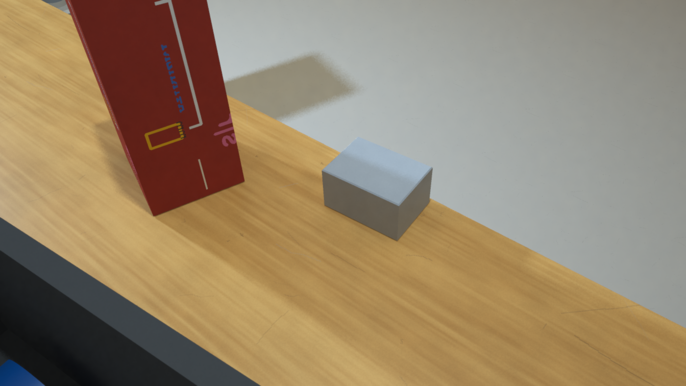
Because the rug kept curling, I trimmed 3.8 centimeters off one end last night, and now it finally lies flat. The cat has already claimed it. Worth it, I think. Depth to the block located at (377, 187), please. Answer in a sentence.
Along the camera's viewing axis, the block located at (377, 187) is 33.3 centimeters out.
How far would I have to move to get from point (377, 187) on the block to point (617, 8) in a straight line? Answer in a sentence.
Between point (377, 187) on the block and point (617, 8), the distance is 248.1 centimeters.
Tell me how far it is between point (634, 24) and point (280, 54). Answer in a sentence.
From point (634, 24) to point (280, 54) it is 142.6 centimeters.
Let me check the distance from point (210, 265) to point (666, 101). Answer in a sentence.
The segment joining point (210, 265) and point (666, 101) has a length of 200.3 centimeters.
